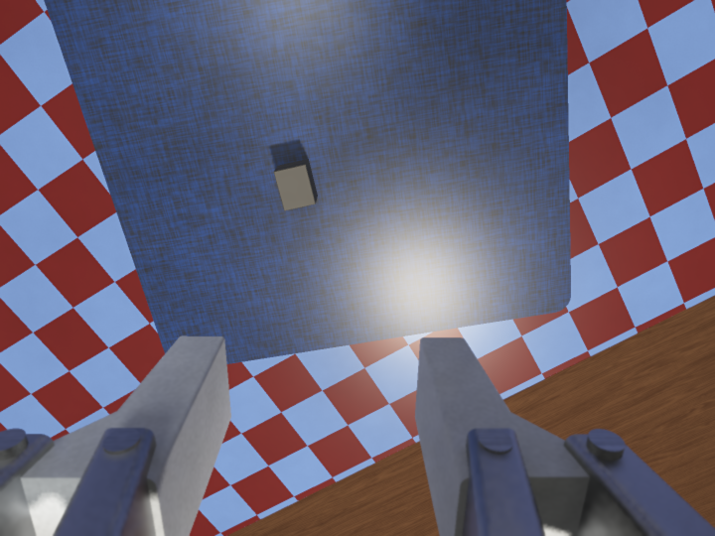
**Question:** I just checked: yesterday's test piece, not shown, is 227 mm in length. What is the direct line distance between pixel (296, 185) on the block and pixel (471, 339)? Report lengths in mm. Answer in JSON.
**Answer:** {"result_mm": 188}

